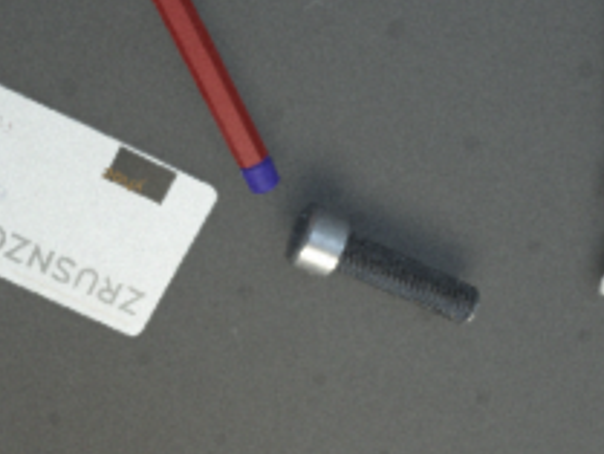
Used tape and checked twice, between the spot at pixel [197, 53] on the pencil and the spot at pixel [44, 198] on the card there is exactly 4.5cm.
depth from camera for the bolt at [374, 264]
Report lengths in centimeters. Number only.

16.9

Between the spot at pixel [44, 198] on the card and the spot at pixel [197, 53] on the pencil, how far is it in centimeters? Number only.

4.5

